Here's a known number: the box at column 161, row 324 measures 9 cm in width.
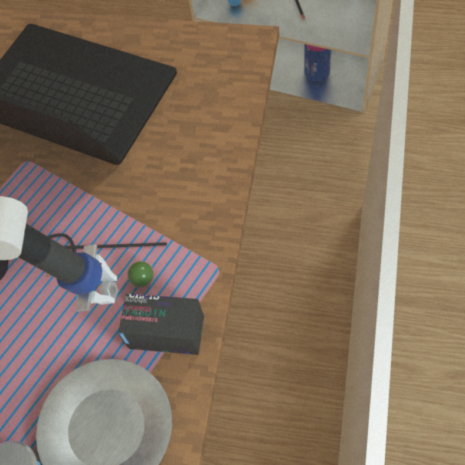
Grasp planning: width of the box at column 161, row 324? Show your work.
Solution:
True size = 9.0 cm (as stated)
There's nothing to calculate: the width is 9.0 cm.
